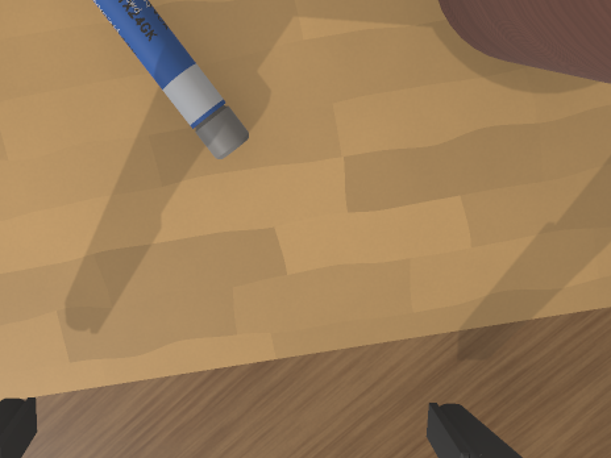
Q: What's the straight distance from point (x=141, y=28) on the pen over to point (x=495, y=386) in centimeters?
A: The distance from point (x=141, y=28) on the pen to point (x=495, y=386) is 13 cm.
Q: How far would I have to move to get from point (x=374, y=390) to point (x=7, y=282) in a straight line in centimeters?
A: As the crow flies, point (x=374, y=390) to point (x=7, y=282) is 10.3 cm.
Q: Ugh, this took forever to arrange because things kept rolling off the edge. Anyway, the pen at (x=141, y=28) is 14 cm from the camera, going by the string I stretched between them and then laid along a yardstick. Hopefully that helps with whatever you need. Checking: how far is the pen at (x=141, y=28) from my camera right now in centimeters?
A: Along the camera's viewing axis, the pen at (x=141, y=28) is 14 cm out.
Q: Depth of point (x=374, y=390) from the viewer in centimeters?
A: The distance from the camera to point (x=374, y=390) is 17.4 cm.
